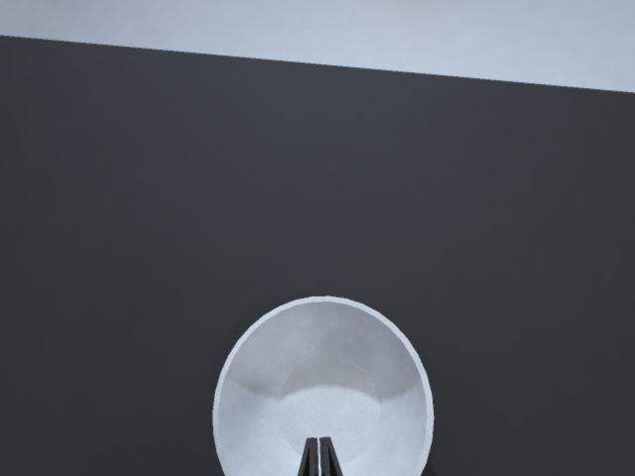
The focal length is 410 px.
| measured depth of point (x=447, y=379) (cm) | 22 |
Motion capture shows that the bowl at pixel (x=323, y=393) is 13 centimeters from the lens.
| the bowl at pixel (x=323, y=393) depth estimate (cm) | 13 |
